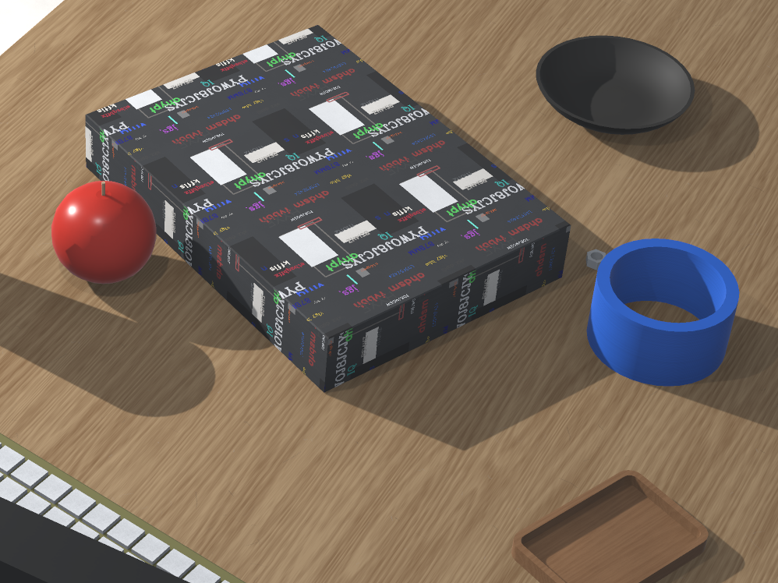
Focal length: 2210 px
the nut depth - 1.54 m
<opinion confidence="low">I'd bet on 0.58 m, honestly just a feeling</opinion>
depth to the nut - 1.54 m
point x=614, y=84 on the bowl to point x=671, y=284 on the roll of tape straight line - 0.25 m
